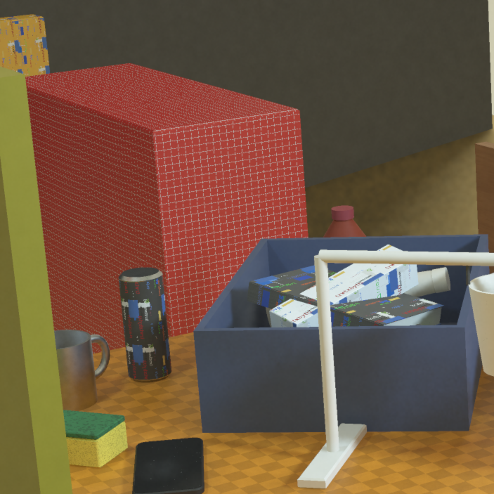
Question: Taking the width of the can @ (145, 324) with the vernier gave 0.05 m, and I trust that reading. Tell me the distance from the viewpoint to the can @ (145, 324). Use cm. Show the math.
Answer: Physical span ≈ 5.0 cm (given)
Endpoints: (124, 326), (166, 322)
Span in the image = √((166 − 124)² + (326 − 322)²) = 42 px
Focal length ≈ 1730 px
Depth = focal length × physical span ÷ span in the image = 1730 × 5.0 ÷ 42 = 206.0 cm
